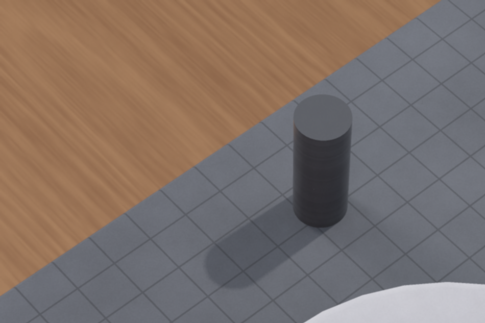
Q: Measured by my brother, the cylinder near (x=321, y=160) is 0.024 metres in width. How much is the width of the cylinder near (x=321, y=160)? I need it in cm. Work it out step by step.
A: Real size ~ 2.4 cm, as given
Answer: 2.4 cm
